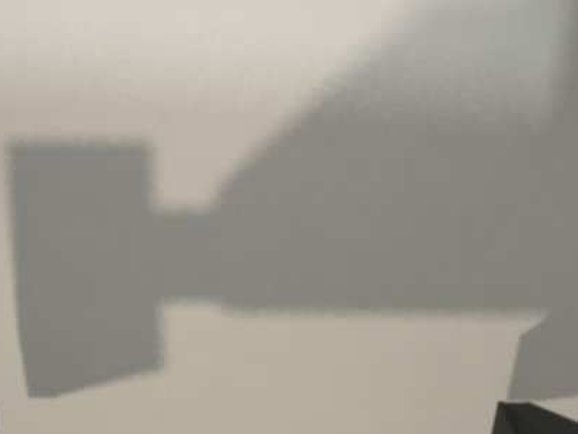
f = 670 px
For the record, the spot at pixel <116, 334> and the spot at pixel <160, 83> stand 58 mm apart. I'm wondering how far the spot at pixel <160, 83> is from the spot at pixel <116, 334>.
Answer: 58 mm
